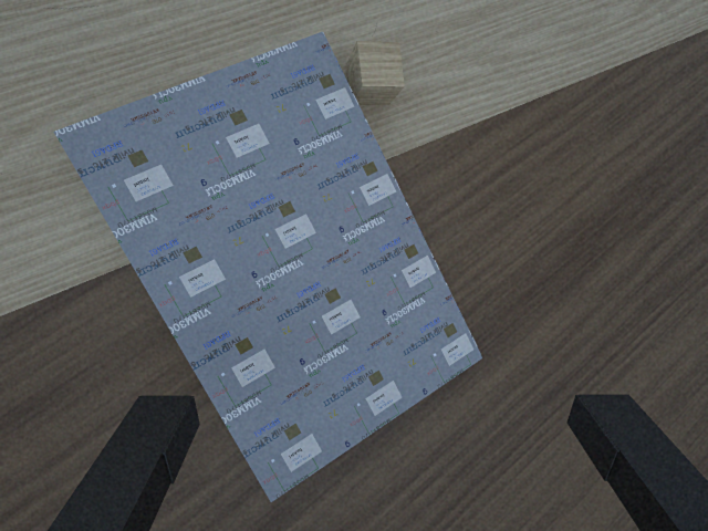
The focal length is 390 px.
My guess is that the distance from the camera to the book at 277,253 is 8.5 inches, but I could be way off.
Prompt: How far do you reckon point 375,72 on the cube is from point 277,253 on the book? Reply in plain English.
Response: Just about 4.4 inches.

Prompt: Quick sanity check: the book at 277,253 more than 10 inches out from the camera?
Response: no

